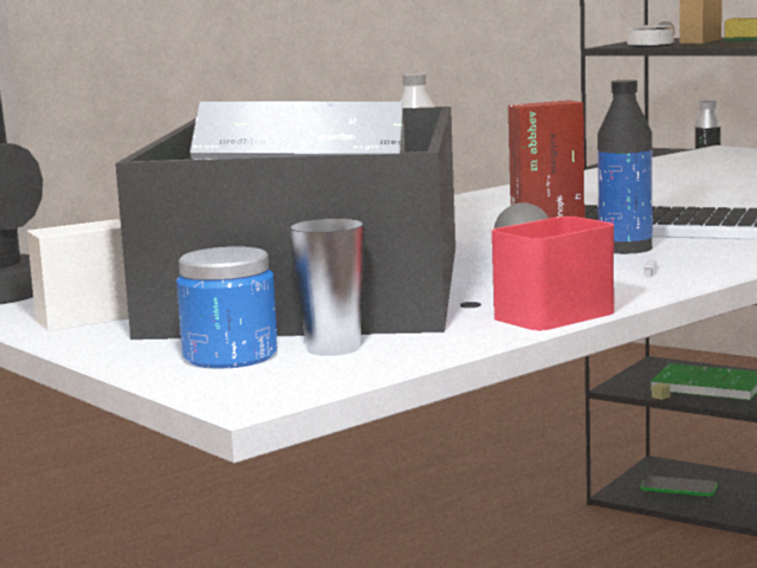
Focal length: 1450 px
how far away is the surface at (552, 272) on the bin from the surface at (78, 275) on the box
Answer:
roughly 1.5 ft
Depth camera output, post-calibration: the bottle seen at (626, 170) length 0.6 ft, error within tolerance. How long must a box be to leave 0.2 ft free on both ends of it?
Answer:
1 ft
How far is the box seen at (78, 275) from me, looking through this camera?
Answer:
roughly 4.4 ft
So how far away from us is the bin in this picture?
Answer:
roughly 4.1 ft
